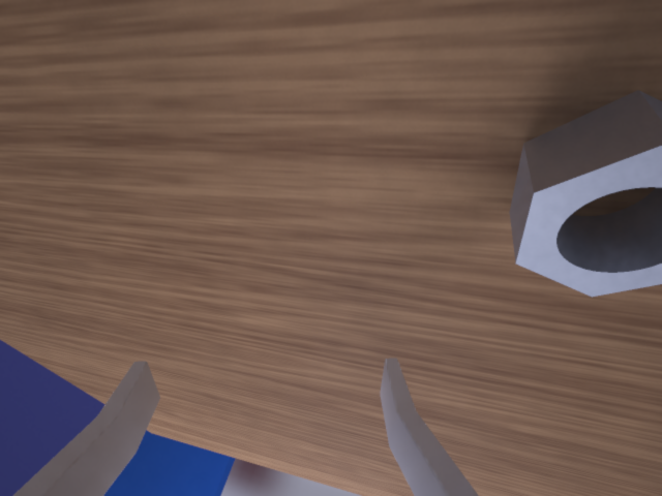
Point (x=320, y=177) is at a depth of 0.11 meters.
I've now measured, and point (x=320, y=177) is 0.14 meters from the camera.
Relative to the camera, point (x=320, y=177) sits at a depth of 0.14 meters.
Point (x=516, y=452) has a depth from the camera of 0.3 meters.
